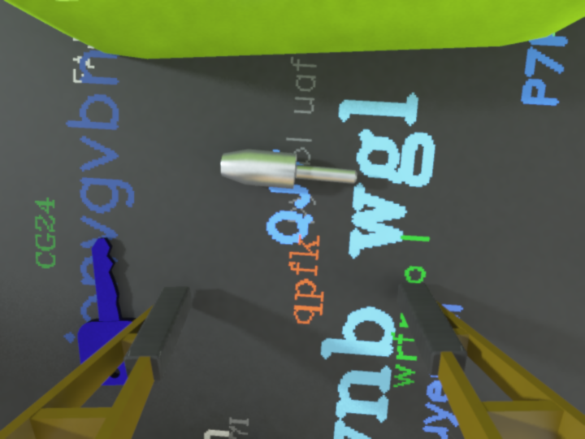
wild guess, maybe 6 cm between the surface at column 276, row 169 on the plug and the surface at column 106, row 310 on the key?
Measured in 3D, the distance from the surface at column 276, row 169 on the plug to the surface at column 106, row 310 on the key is 7 cm.
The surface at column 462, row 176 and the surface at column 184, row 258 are 9 cm apart.
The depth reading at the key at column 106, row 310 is 13 cm.
